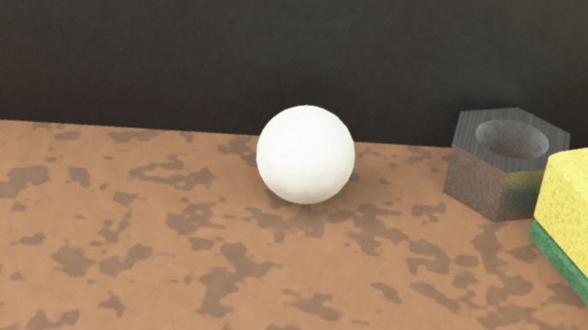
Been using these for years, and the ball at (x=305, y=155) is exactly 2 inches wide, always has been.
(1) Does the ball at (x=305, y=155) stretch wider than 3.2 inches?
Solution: no
